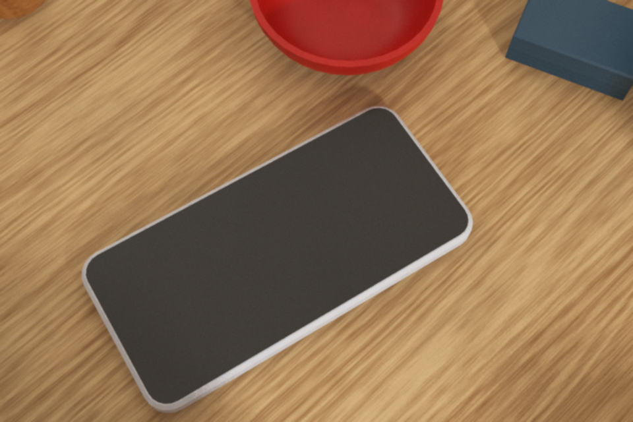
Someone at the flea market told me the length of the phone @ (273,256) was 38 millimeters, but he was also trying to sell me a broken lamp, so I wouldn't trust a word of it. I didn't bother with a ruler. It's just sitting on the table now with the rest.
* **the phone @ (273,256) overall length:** 147 millimeters
